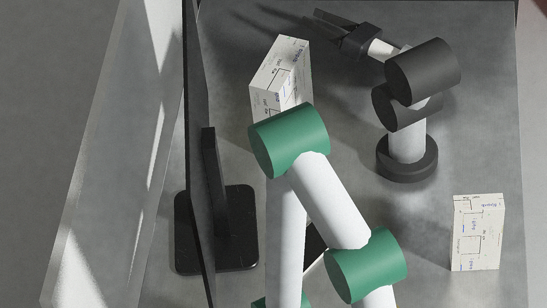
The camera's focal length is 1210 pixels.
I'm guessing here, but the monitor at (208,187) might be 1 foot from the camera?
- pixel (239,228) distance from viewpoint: 8 feet
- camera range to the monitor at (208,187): 8 feet
